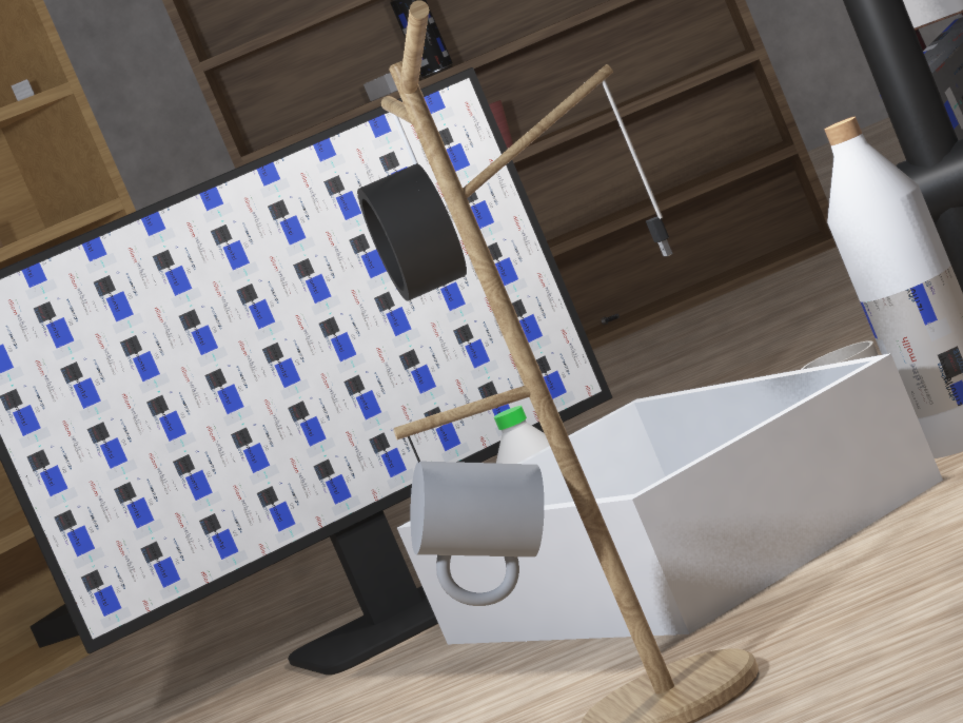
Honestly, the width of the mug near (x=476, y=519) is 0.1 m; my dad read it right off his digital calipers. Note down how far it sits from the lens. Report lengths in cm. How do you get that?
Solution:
Real span ≈ 10.0 cm, as given
Edge pixels: (411, 533), (542, 533)
Span in pixels = 542 - 411 = 131 px
Focal length ≈ 2660 px
Distance = focal length × real span / span in pixels = 2660 × 10.0 / 131 = 203.1 cm
